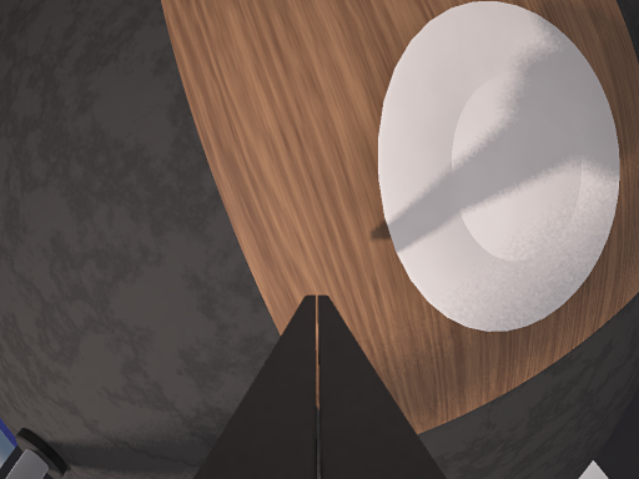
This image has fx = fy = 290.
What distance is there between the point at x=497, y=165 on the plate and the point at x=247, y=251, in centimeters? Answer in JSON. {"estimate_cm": 14.9}
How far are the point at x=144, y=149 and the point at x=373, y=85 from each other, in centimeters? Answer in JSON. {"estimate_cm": 12.6}
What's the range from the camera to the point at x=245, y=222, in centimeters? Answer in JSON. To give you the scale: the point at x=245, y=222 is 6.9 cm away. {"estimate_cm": 6.9}
